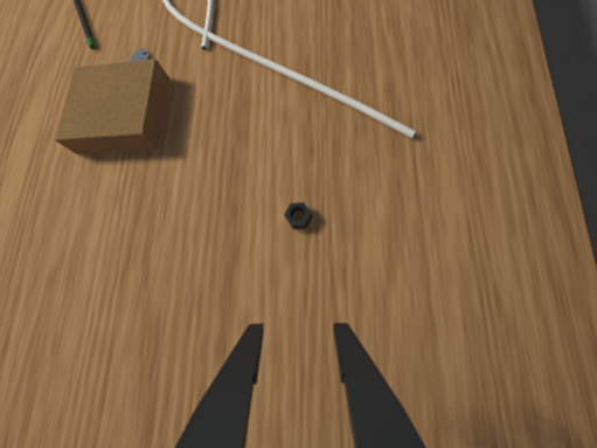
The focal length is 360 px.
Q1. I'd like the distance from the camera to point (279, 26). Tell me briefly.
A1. About 36.3 centimetres from the camera.

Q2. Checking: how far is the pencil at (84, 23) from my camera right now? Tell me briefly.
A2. Maybe 39.8 centimetres.

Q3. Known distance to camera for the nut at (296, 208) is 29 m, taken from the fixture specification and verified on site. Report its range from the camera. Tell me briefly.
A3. I think there's been a mix-up: it looks like 29.3 centimetres, not 29 m.

